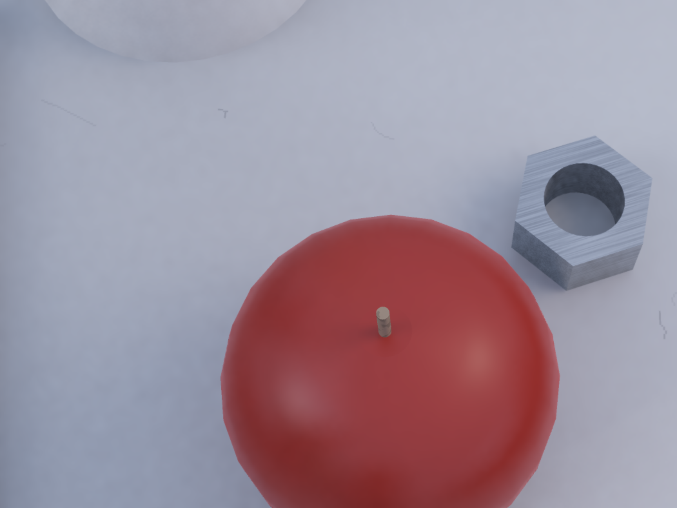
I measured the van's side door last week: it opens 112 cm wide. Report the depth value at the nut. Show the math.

Real size ~ 3.2 cm
Endpoints: (518, 204), (645, 222)
Size in pixels = sqrt((645 - 518)**2 + (222 - 204)**2) = 128 px
Focal length ~ 1200 px
Distance = focal length * real size / size in pixels = 1200 * 3.2 / 128 = 30.0 cm
